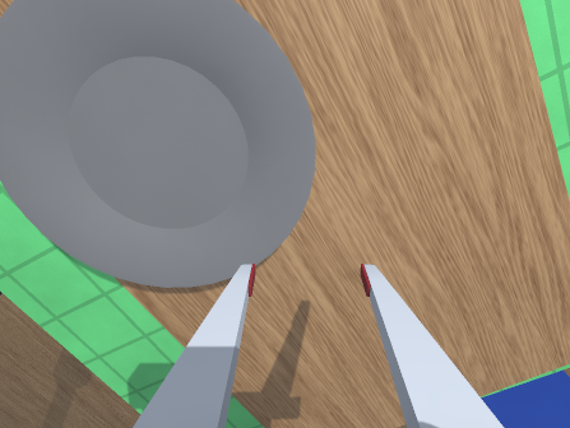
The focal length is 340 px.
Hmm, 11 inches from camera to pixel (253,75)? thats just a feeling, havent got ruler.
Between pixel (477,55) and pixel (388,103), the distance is 2 inches.
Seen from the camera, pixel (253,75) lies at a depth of 7 inches.
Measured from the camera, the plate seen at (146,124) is 8 inches away.
